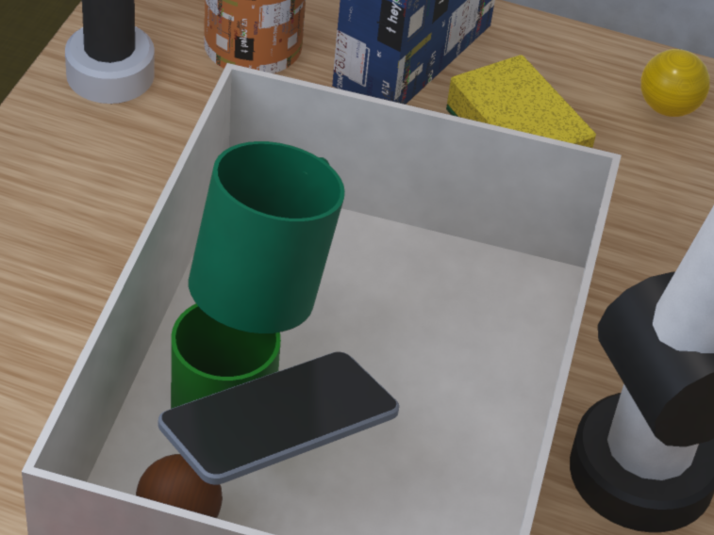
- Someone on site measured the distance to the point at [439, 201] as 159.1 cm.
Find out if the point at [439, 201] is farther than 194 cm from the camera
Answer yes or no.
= no
